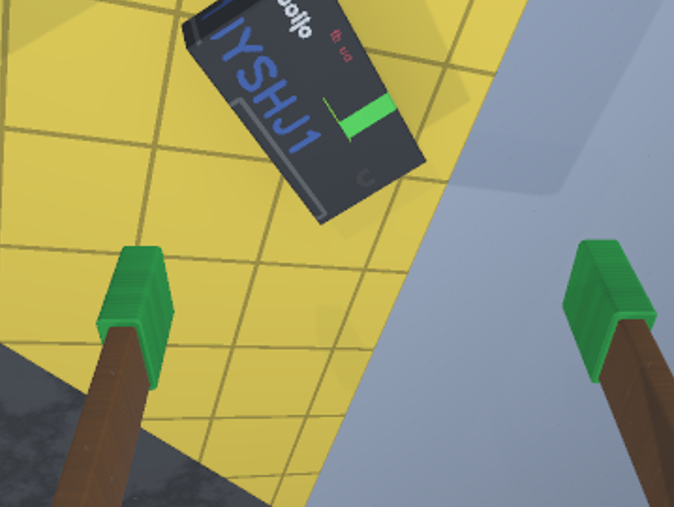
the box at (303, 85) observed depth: 8.5 inches
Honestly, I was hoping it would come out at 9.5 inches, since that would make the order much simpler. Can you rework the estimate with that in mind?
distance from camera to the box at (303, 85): 8.5 inches
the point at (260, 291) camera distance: 11.6 inches
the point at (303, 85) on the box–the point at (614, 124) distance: 56.4 inches
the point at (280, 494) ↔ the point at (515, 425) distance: 74 inches
